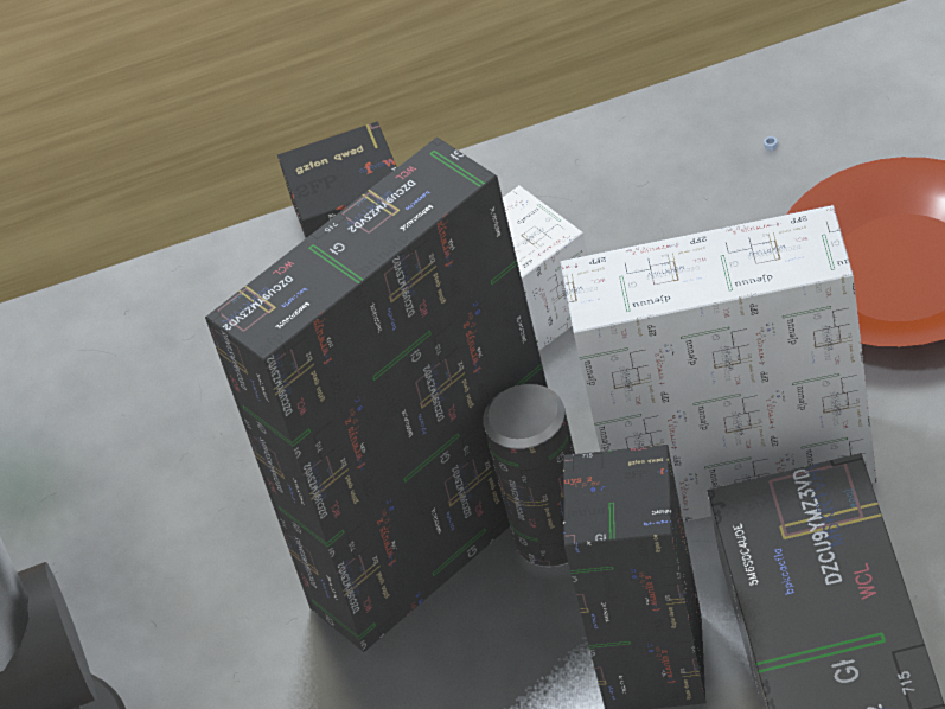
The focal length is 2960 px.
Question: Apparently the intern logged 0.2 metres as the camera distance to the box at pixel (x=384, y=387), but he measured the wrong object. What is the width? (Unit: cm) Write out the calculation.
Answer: Depth ≈ 187.5 cm
Opposite edges: (251, 447), (536, 345)
Size in the image = √((536 - 251)² + (447 - 345)²) = 303 px
True size = depth · size in the image / focal length = 187.5 · 303 / 2960 = 19.2 cm
